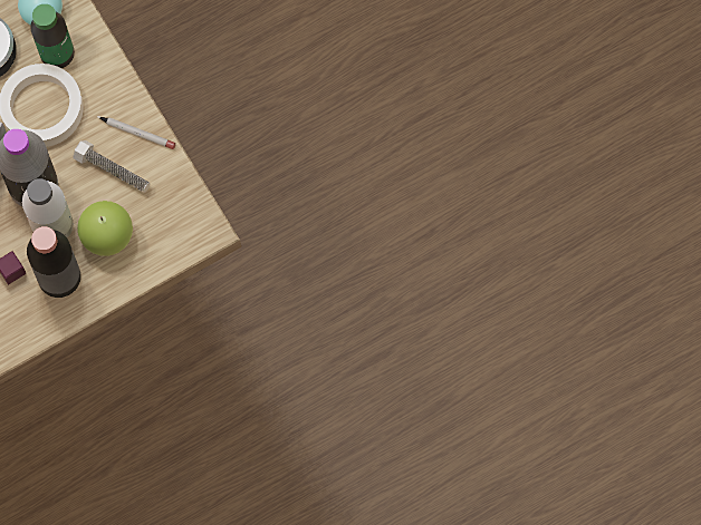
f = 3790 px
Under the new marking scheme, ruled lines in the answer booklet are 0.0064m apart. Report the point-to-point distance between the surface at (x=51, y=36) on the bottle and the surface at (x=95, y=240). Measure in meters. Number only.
0.27

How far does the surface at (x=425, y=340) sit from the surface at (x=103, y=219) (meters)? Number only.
0.85

